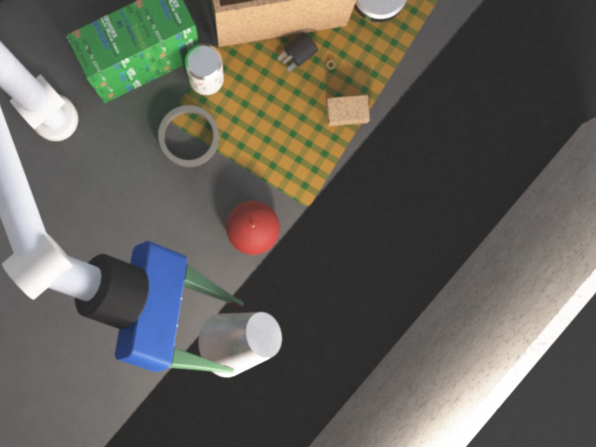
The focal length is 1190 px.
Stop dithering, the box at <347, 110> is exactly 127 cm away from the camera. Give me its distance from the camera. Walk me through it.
Depth = 127.0 cm (from the question)
So the depth is 127.0 cm.
